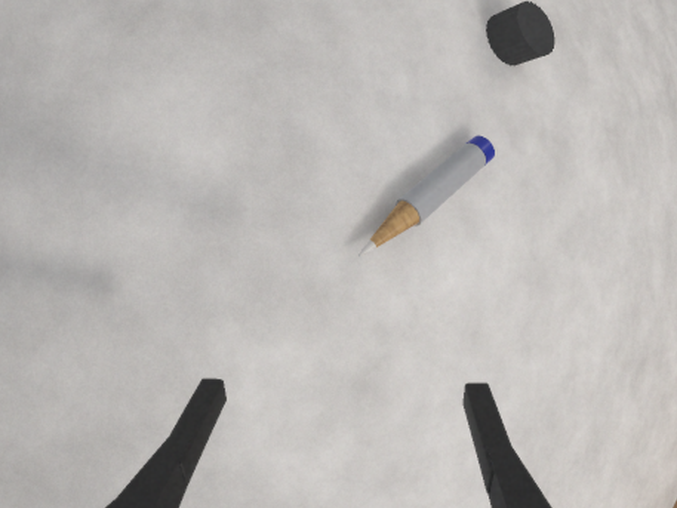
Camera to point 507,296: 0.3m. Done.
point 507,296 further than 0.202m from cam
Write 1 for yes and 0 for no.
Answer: 1
